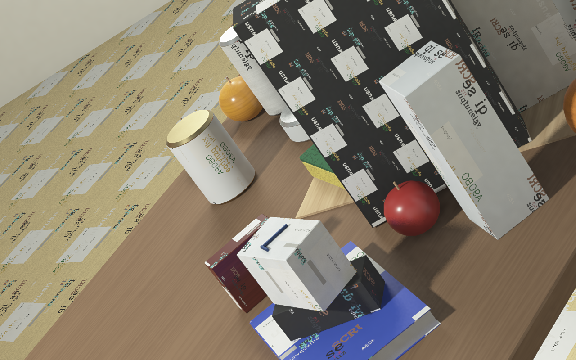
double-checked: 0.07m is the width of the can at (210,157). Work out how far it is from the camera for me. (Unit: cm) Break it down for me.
Real size ≈ 7.0 cm, as given
Edges: (188, 174), (233, 140)
Size in the image = √((233 - 188)² + (174 - 140)²) = 56 px
Focal length ≈ 1450 px
Distance = focal length × real size / size in the image = 1450 × 7.0 / 56 = 181.2 cm
